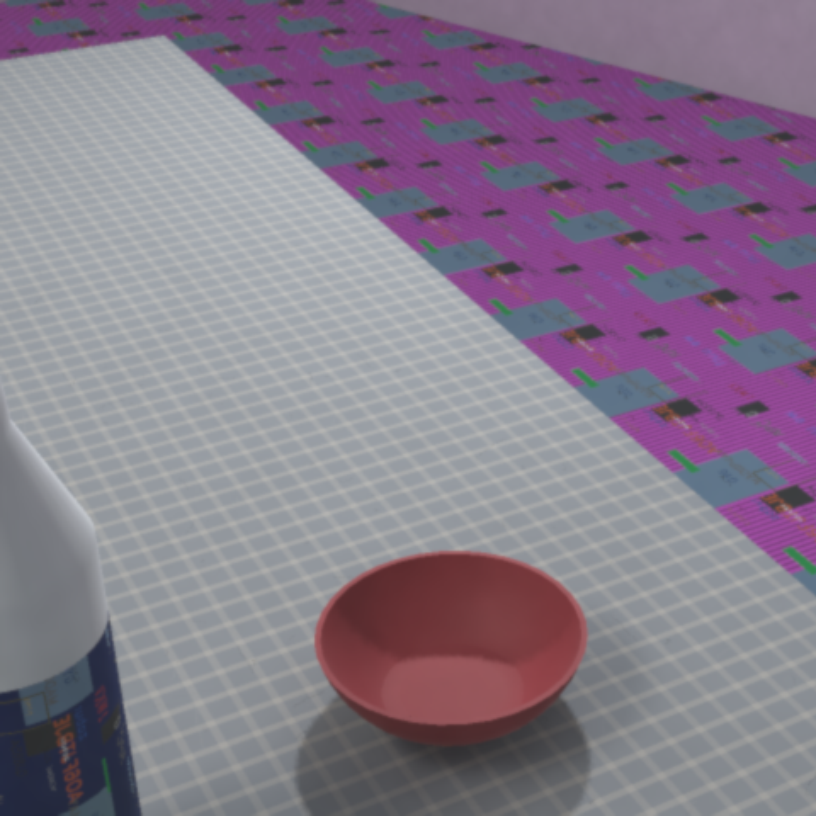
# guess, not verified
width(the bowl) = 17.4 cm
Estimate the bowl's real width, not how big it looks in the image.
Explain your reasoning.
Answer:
Distance from the camera ≈ 76.2 cm
Edges: (315, 648), (585, 648)
Span in the image = 585 − 315 = 270 px
Focal length ≈ 1590 px
Actual span = distance from the camera × span in the image ÷ focal length = 76.2 × 270 ÷ 1590 = 12.9 cm
